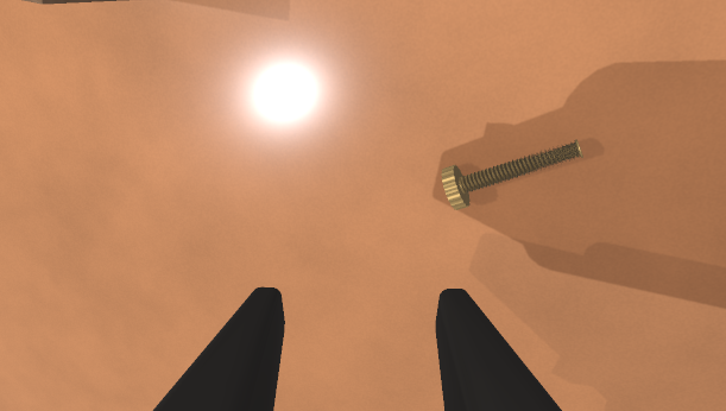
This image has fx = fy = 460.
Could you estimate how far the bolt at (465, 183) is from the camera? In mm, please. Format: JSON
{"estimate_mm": 123}
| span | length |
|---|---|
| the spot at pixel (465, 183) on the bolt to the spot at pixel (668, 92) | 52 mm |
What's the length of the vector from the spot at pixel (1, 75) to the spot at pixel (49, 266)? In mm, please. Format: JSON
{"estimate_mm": 81}
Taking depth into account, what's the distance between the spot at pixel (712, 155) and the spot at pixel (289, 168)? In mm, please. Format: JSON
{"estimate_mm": 113}
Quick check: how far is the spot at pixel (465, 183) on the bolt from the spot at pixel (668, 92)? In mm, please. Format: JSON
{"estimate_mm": 52}
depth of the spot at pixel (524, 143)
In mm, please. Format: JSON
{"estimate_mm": 121}
